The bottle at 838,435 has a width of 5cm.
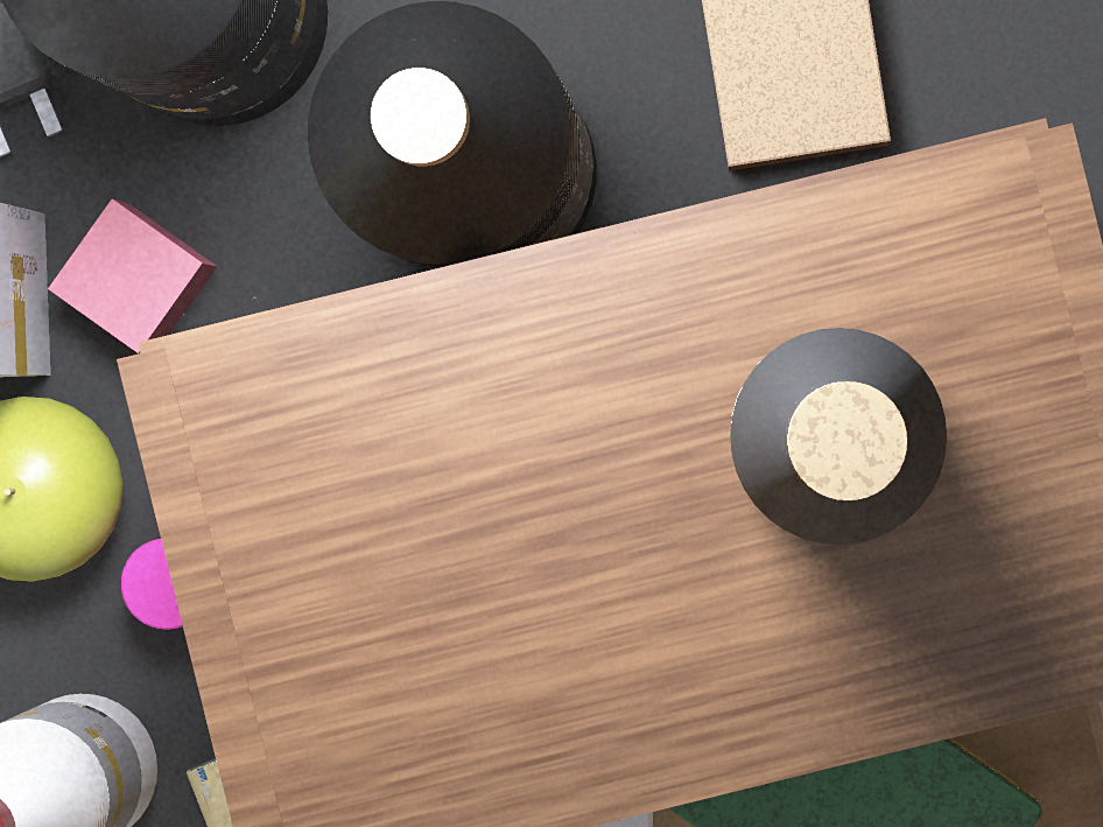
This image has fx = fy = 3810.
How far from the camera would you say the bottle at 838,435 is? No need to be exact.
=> 81cm
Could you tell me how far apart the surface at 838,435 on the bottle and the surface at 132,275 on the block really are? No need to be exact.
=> 48cm
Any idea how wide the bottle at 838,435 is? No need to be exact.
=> 5cm
